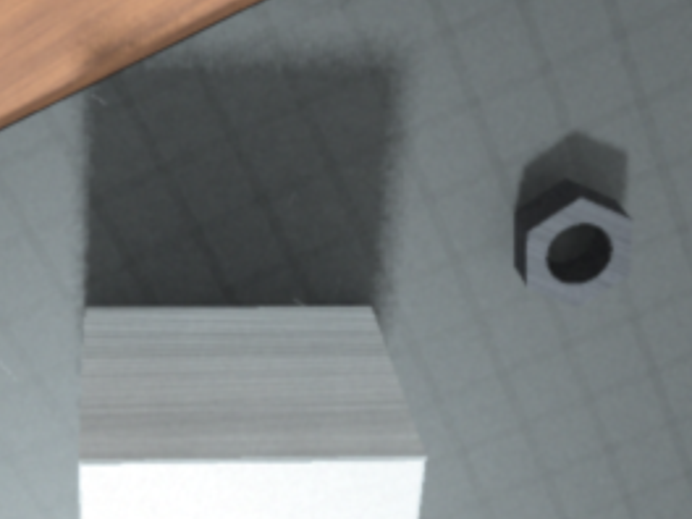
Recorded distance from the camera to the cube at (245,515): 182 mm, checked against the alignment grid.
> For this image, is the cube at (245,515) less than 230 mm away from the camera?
yep
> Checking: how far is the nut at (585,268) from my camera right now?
222 mm
